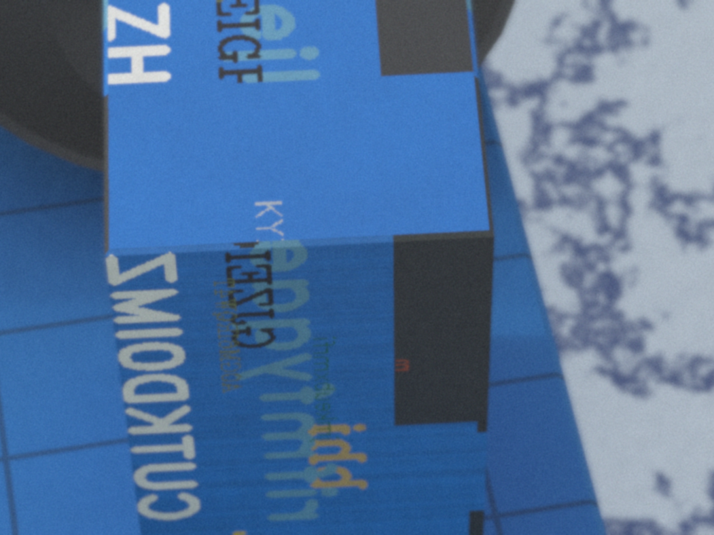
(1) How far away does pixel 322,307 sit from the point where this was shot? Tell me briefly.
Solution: The depth is 50.1 cm.
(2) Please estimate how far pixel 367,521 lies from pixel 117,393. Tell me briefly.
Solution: That's roughly 12.5 cm.
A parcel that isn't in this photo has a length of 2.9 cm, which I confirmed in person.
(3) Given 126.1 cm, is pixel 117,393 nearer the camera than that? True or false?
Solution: true
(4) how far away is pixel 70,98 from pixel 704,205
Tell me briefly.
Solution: 97.9 cm or so.
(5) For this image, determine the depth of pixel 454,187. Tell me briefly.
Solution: Somewhere near 49.3 cm.
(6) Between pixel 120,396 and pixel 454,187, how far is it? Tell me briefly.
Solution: Approximately 18.8 cm.
